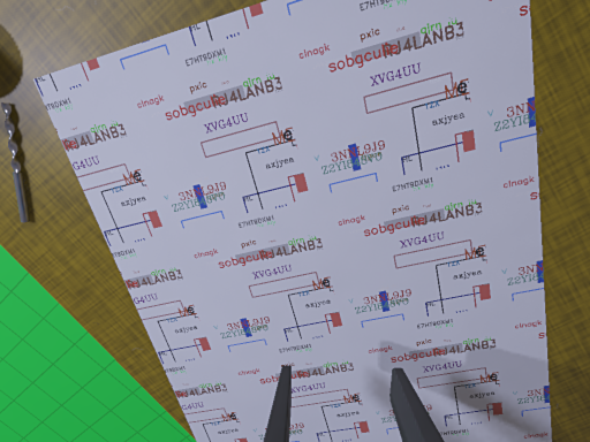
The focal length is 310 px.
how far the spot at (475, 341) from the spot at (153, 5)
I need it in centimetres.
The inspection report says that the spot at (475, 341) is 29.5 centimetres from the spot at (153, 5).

29.5

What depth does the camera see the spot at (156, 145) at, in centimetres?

19.5

